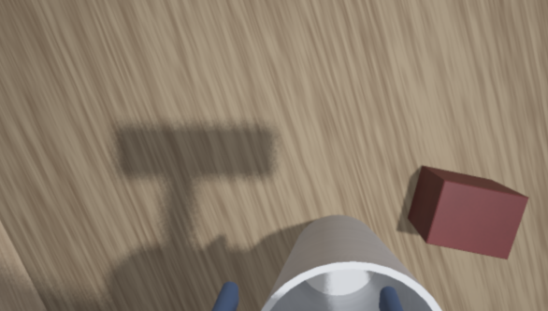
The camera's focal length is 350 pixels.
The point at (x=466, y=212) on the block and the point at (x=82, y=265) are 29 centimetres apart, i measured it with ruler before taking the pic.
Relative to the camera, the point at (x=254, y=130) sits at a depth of 26 centimetres.
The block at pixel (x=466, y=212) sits 20 centimetres from the camera.
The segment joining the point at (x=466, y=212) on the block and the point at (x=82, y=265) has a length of 29 centimetres.
